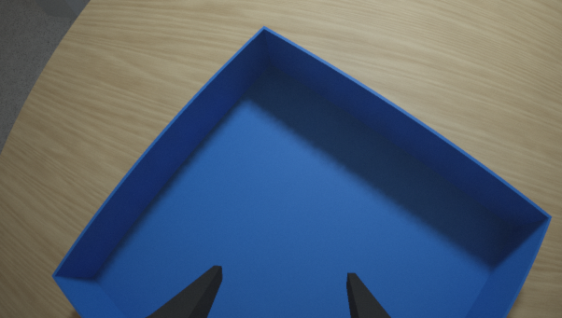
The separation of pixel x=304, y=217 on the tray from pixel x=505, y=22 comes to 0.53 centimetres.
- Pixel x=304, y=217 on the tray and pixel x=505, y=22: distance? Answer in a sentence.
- It looks closer to 28 centimetres, so I'd double-check that 0.53 centimetres.
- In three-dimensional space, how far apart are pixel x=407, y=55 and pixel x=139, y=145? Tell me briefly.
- About 23.5 centimetres.
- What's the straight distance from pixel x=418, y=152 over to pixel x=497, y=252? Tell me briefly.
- Roughly 9.7 centimetres.
